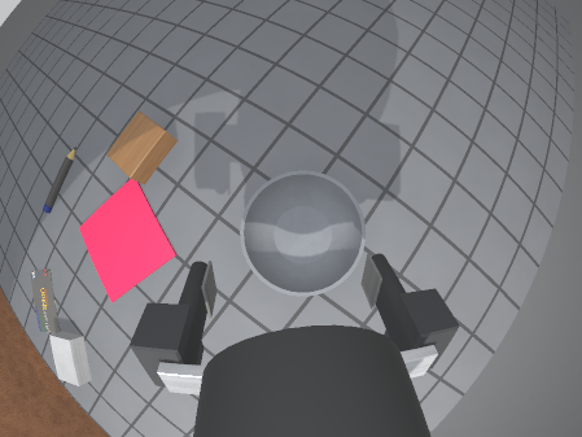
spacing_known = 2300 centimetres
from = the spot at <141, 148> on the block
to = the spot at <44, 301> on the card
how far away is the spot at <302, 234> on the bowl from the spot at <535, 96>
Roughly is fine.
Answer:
38 centimetres
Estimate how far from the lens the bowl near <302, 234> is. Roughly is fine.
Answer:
23 centimetres
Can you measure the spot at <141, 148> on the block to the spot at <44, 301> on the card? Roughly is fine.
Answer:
About 25 centimetres, going by the photo. Is 2300 centimetres a typo?
